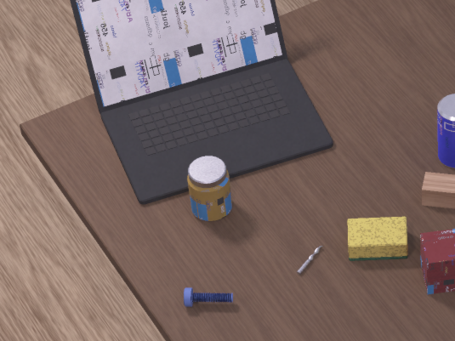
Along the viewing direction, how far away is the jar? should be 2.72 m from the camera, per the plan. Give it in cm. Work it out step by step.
Physical size ≈ 10.8 cm
Endpoints: (205, 157), (214, 220)
Size in the image = √((214 − 205)² + (220 − 157)²) = 64 px
Focal length ≈ 2060 px
Depth = focal length × physical size ÷ size in the image = 2060 × 10.8 ÷ 64 = 347.6 cm
